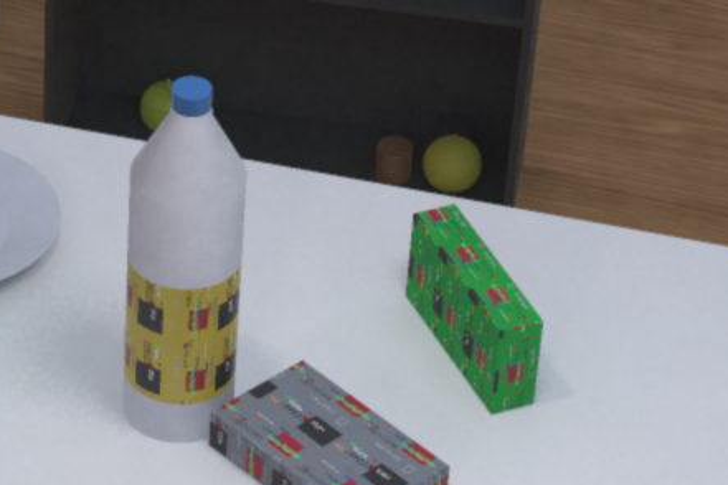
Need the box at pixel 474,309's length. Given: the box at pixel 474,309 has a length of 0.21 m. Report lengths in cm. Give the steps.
True size = 21.0 cm, as given
So the length is 21.0 cm.
